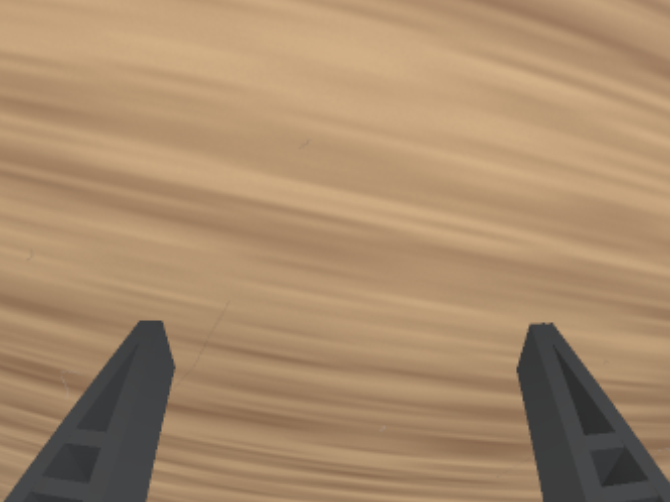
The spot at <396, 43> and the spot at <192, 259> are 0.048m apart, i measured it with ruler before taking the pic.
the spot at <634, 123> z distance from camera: 0.084m
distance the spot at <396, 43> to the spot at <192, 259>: 0.048m
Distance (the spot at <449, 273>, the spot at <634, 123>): 0.039m
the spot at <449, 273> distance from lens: 0.101m
